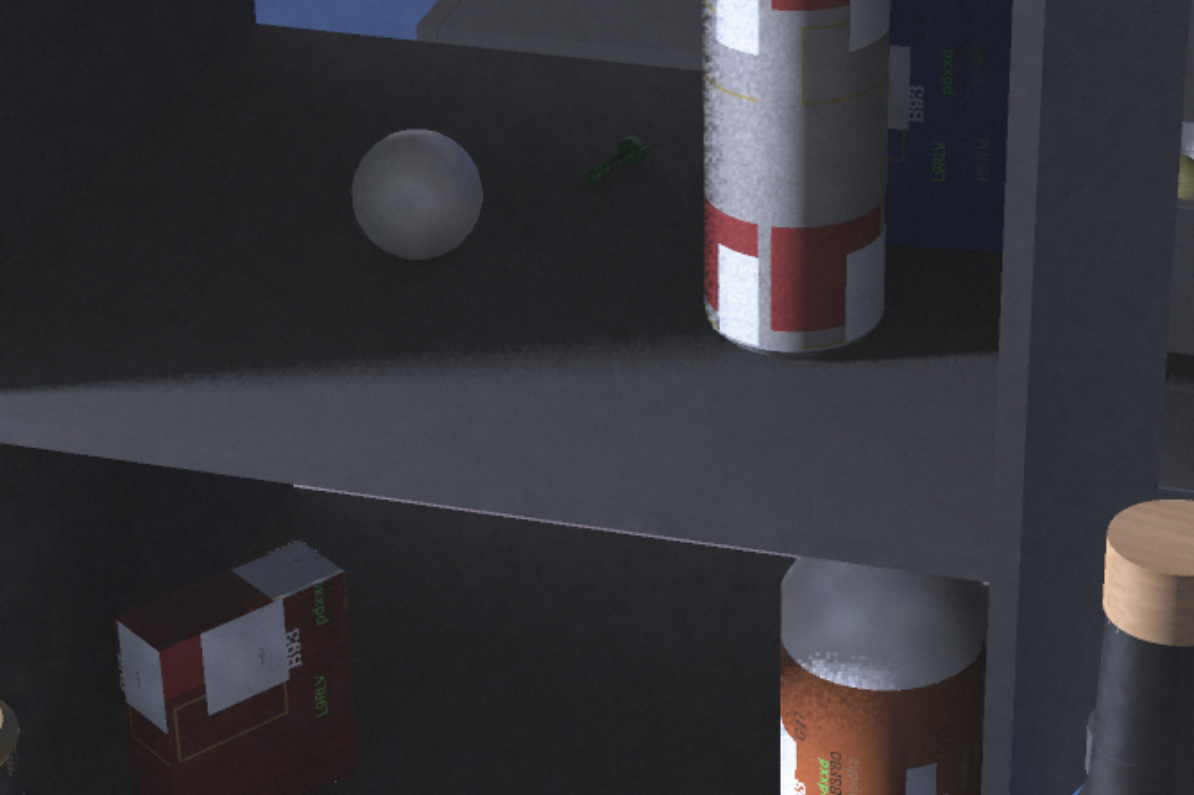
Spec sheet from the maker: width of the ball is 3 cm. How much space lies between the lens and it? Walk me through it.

Physical span ≈ 3.0 cm, as given
Endpoints: (353, 194), (480, 194)
Apparent span = 480 − 353 = 127 px
Focal length ≈ 3250 px
Distance from the camera = focal length × physical span ÷ apparent span = 3250 × 3.0 ÷ 127 = 76.8 cm
